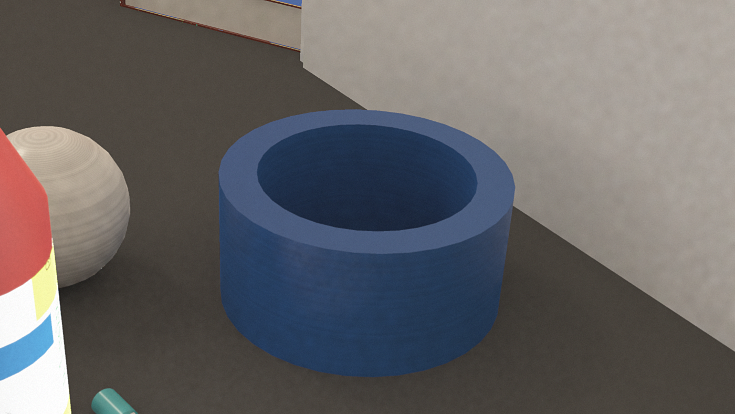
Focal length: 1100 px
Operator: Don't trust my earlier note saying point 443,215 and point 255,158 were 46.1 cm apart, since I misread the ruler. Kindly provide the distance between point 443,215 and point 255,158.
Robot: 7.7 cm
